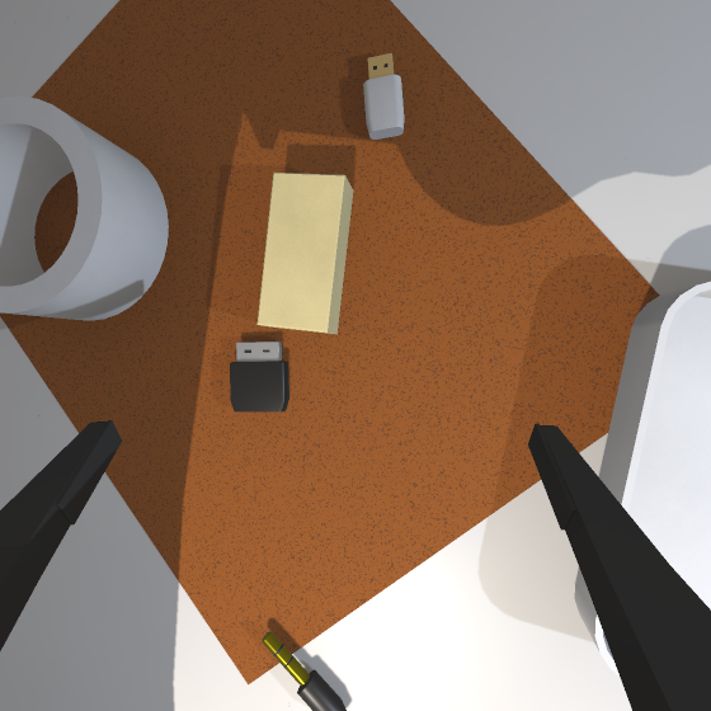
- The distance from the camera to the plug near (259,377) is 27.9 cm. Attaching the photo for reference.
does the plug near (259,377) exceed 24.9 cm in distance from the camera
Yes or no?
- Yes
